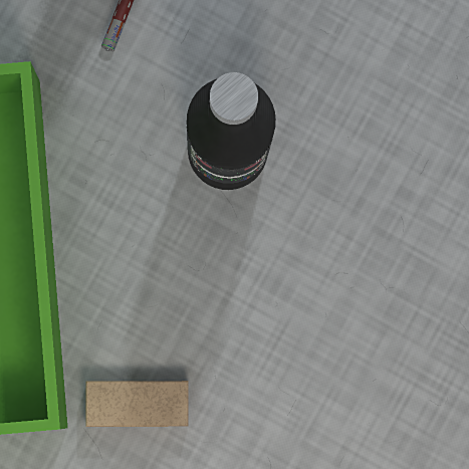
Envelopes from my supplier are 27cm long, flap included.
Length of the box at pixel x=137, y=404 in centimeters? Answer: 7.4
